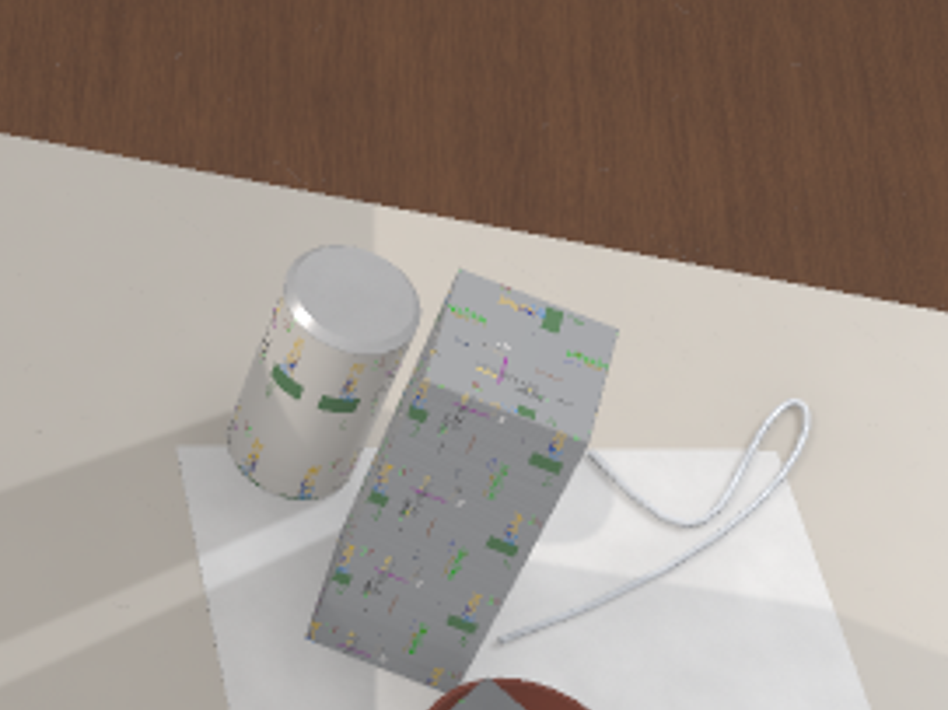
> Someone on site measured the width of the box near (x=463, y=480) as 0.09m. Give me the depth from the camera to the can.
~1.57m
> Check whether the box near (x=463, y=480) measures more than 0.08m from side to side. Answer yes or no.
yes
